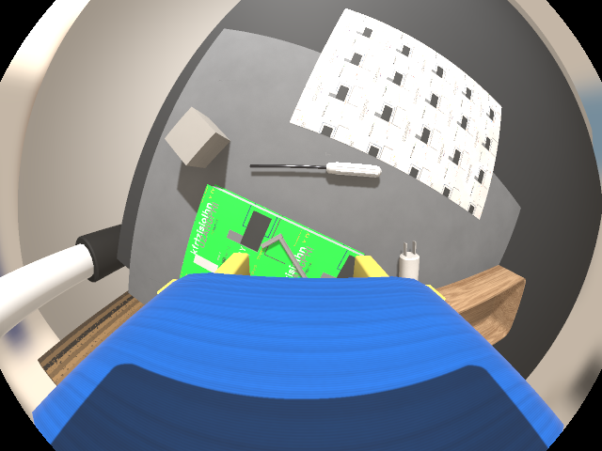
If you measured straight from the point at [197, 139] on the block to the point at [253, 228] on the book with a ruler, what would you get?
4.3 inches

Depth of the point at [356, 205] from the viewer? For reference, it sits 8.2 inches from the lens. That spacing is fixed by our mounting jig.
8.2 inches from the camera.

